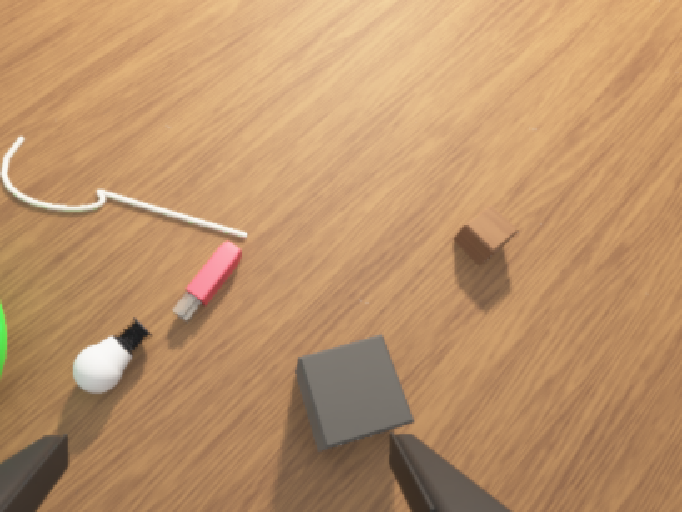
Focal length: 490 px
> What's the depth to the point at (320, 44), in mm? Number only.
406
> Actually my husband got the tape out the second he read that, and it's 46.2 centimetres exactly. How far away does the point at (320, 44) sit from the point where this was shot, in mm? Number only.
462
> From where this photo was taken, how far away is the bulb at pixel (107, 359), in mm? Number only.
299
